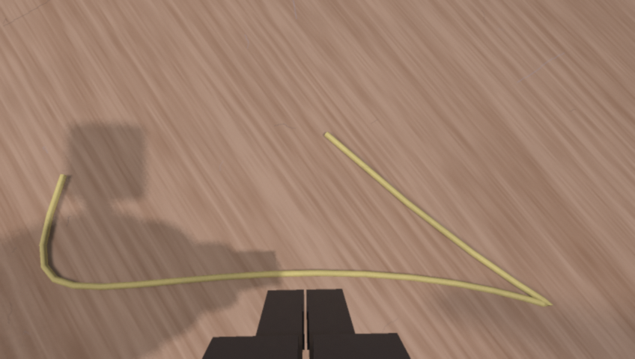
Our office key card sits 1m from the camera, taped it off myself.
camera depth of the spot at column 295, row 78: 0.291m
